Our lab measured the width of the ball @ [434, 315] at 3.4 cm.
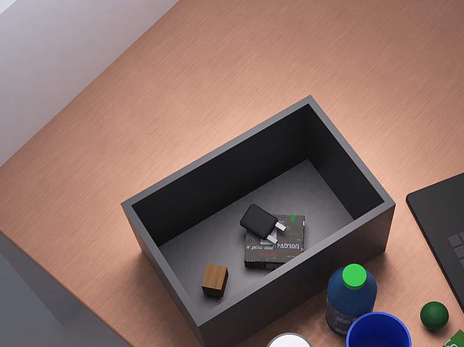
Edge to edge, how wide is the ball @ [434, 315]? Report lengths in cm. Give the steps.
Physical span ≈ 3.4 cm, as given
So the width is 3.4 cm.
